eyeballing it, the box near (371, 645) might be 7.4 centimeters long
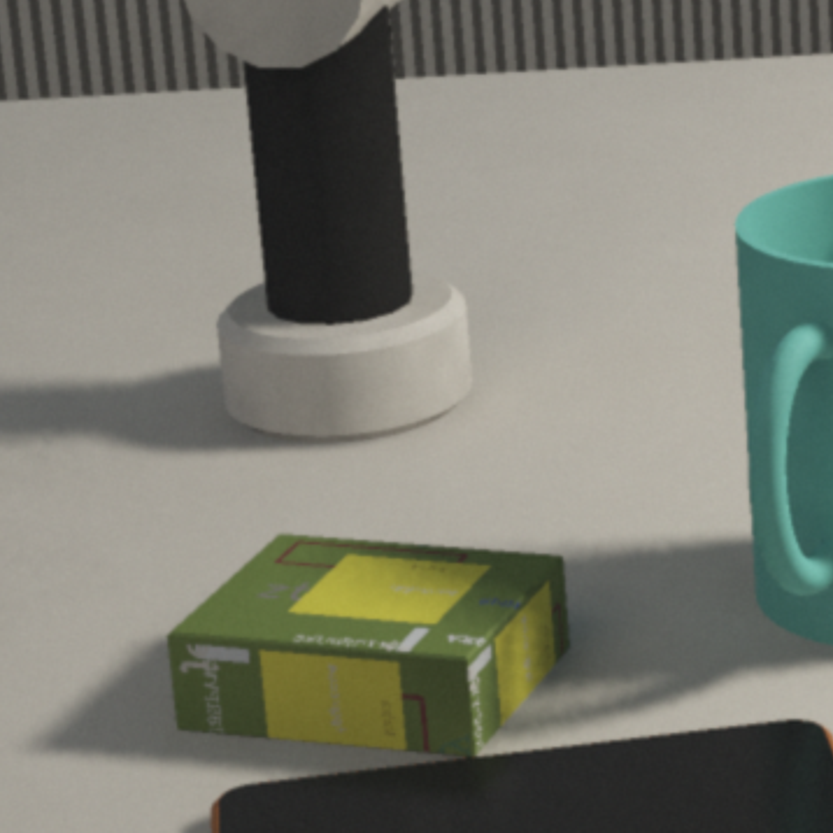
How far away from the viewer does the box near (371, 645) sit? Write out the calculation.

Real span ≈ 10.2 cm
Edges: (173, 629), (556, 659)
Apparent span = √((556 − 173)² + (659 − 629)²) = 384 px
Focal length ≈ 3810 px
Distance from the camera = focal length × real span / apparent span = 3810 × 10.2 / 384 = 101.2 cm
